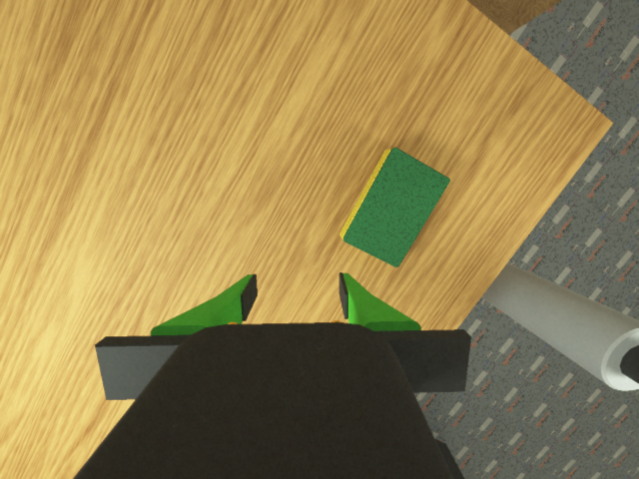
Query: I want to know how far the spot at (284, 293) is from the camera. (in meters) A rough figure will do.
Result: approximately 0.32 meters
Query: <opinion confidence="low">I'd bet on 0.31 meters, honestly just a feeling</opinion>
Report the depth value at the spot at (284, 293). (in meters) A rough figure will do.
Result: approximately 0.32 meters
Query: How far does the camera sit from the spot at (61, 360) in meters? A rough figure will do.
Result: approximately 0.32 meters
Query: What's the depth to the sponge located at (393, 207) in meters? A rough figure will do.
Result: approximately 0.27 meters
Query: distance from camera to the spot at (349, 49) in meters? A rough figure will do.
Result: approximately 0.26 meters
